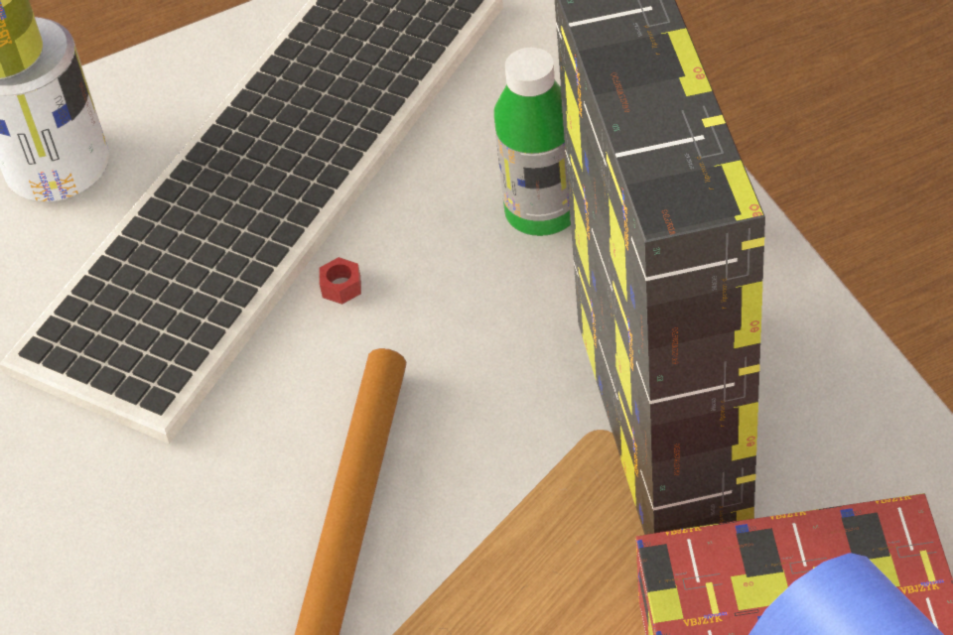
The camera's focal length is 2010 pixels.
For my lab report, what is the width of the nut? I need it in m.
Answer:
0.026m
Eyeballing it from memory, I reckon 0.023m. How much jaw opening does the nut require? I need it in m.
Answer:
0.026m
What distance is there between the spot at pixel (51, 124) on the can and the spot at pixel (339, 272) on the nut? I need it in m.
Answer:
0.215m
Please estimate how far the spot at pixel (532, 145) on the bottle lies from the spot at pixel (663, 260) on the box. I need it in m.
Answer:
0.324m
